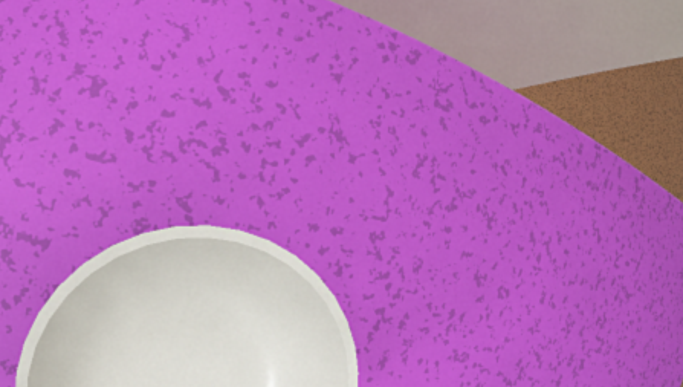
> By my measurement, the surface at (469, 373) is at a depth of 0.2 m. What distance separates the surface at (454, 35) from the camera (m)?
0.463
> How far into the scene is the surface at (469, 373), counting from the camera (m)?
0.2
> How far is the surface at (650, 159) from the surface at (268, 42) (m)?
1.513
